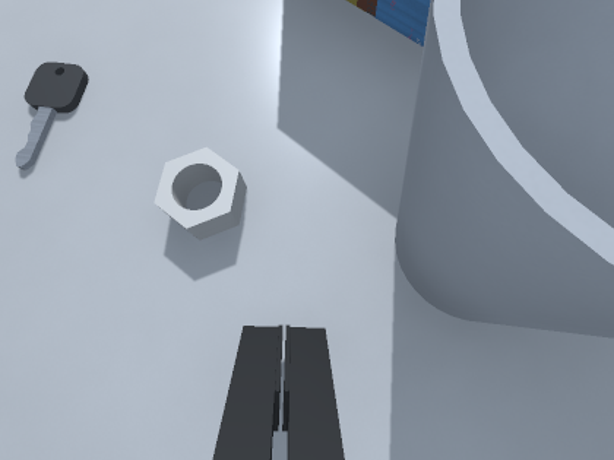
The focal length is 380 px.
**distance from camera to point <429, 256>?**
3.2in

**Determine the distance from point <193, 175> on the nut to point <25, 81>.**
3.7in

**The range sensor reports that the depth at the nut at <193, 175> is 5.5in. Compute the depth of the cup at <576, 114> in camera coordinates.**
4in

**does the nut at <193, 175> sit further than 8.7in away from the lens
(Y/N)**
N

